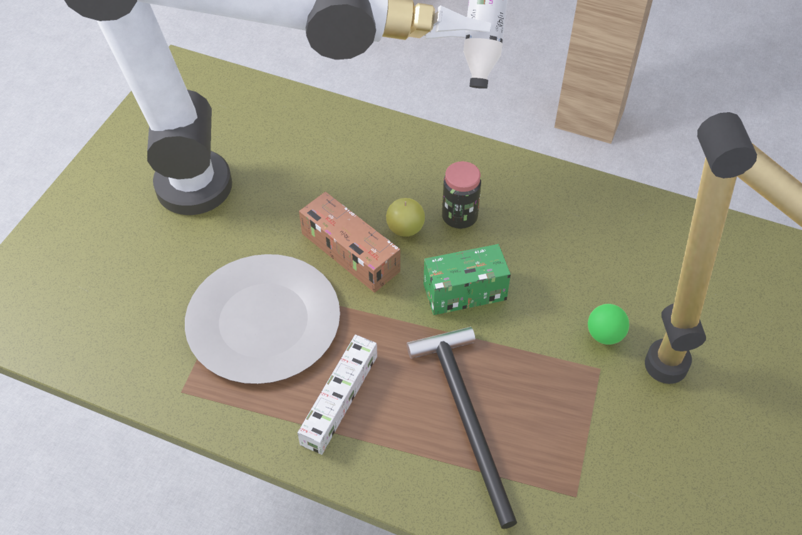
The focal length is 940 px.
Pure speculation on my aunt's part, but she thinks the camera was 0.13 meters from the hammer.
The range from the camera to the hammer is 1.45 meters.
